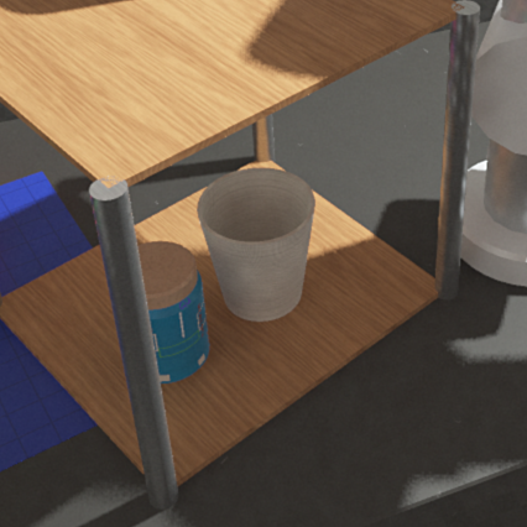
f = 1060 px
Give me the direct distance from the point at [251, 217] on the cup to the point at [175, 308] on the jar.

about 13.3 centimeters

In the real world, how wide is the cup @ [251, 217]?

about 7.8 centimeters

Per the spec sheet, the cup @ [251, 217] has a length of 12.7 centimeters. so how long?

12.7 centimeters

